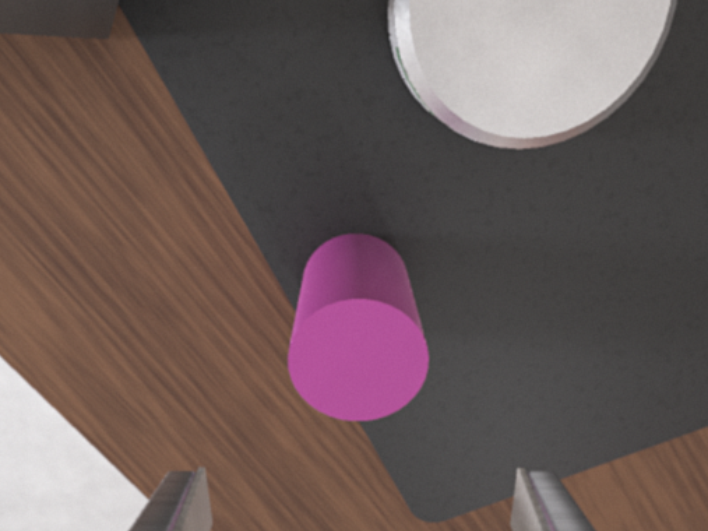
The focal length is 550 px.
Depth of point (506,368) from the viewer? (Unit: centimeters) 24.9 cm.
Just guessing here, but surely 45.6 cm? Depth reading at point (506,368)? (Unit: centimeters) 24.9 cm.
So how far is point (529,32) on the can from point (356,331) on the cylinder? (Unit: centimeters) 10.4 cm.
